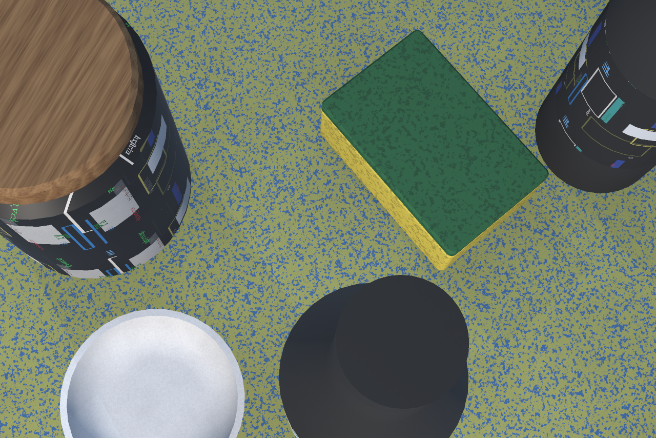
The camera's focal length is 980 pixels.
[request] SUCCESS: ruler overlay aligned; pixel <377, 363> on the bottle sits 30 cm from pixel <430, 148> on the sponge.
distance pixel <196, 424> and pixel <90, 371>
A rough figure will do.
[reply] About 7 cm
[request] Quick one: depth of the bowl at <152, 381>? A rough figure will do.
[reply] About 59 cm
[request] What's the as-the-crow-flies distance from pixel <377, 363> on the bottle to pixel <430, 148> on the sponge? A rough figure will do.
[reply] 30 cm
